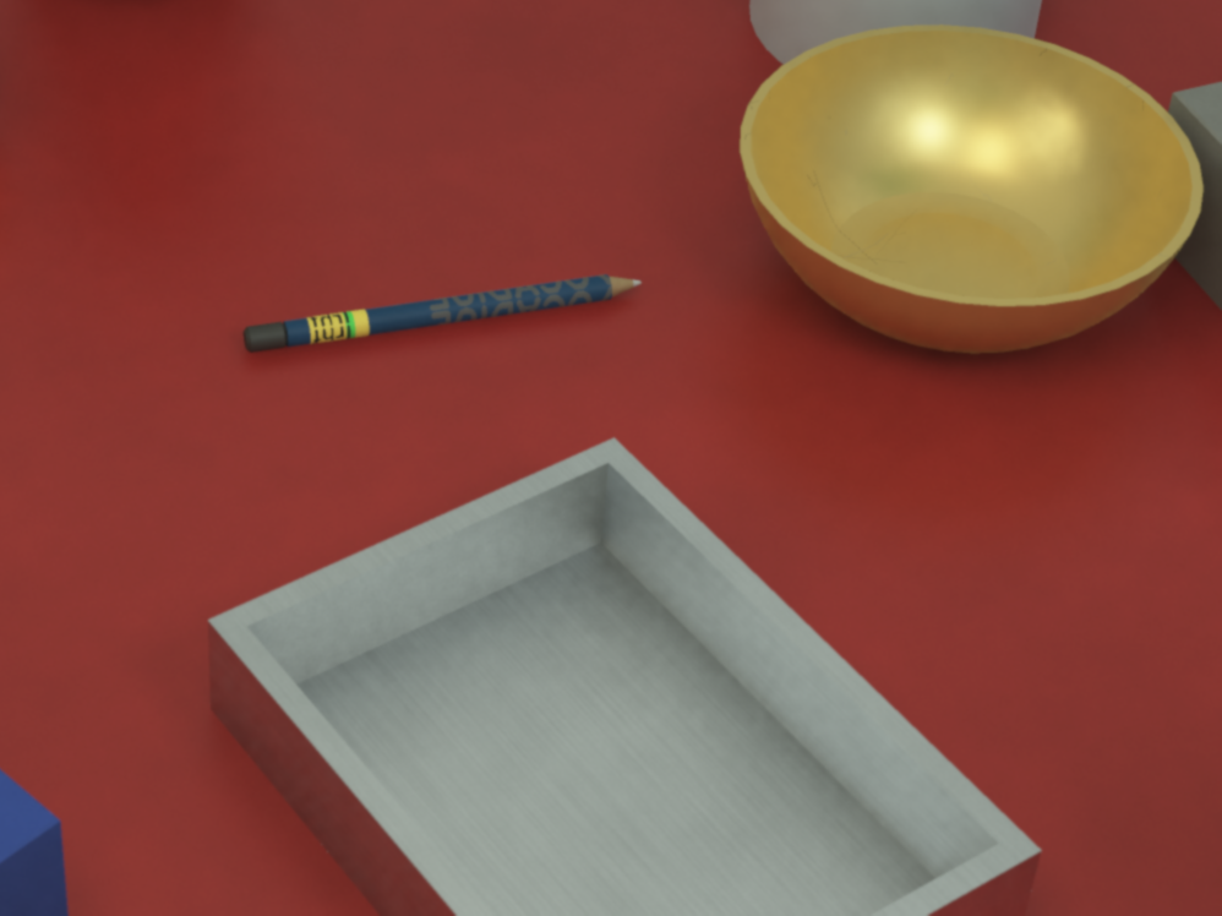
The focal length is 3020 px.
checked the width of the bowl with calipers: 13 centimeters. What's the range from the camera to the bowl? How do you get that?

Real size ≈ 13.0 cm (as stated)
Edges: (745, 172), (1200, 207)
Size in the image = √((1200 - 745)² + (207 - 172)²) = 456 px
Depth = focal length · real size / size in the image = 3020 · 13.0 / 456 = 86.1 cm
